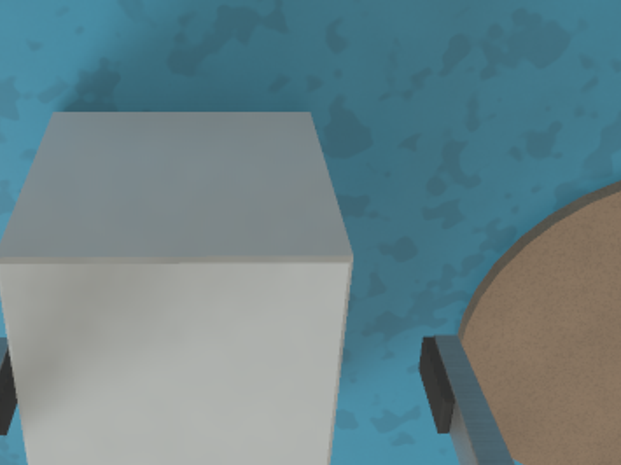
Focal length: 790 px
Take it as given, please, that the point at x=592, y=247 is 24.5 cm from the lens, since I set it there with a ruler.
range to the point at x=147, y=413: 17 cm
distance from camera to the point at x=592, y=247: 24.5 cm
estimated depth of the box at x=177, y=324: 15.8 cm
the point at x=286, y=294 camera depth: 15.7 cm
